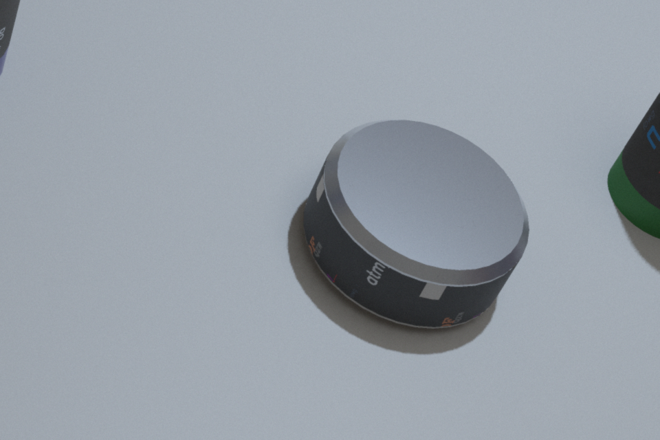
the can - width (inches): 3.3
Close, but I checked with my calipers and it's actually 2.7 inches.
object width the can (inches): 2.7
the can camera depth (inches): 20.2
